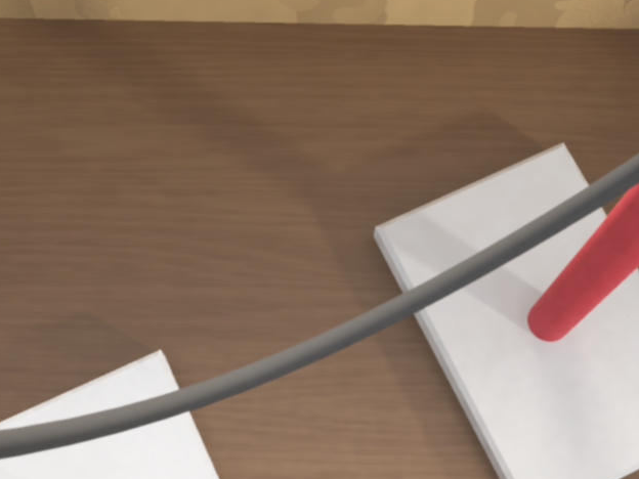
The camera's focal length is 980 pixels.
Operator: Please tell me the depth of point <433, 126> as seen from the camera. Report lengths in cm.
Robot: roughly 41 cm
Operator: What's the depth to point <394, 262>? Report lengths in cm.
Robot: roughly 38 cm
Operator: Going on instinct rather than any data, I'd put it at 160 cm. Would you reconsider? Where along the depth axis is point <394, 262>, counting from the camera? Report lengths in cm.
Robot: roughly 38 cm
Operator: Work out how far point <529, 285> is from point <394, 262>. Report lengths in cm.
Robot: roughly 5 cm
